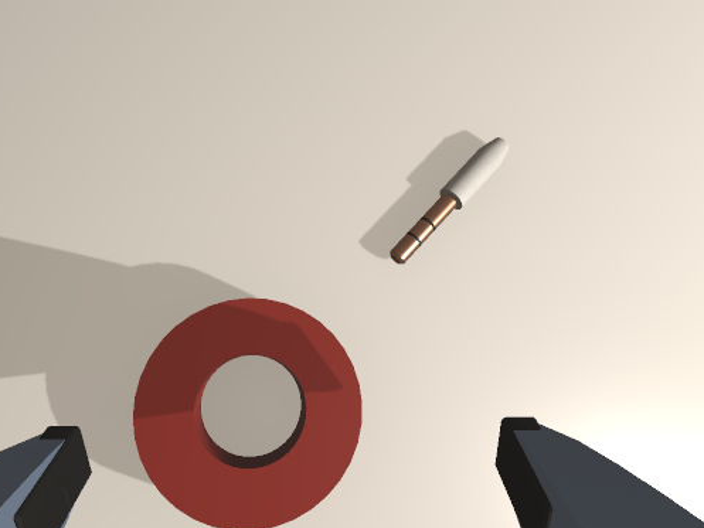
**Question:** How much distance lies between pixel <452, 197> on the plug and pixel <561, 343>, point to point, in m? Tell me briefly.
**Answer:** Estimated: 0.065 m.

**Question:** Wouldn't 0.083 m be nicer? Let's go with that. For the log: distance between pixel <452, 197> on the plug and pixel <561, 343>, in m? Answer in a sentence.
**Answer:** They're about 0.065 m apart.

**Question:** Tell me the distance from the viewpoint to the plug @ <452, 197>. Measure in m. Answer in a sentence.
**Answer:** I'd say 0.179 m.

